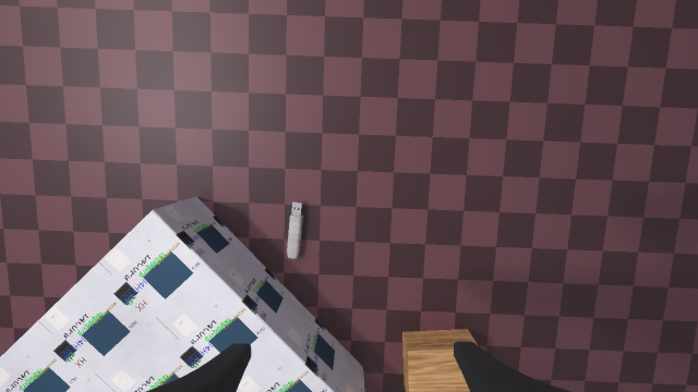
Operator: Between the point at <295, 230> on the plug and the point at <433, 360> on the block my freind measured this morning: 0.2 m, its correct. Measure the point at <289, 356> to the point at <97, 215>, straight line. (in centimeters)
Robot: Straight-line distance, the point at <289, 356> to the point at <97, 215>: 26.8 centimeters.
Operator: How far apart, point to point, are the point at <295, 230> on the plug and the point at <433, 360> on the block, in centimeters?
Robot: The straight-line distance between the point at <295, 230> on the plug and the point at <433, 360> on the block is 20 centimeters.
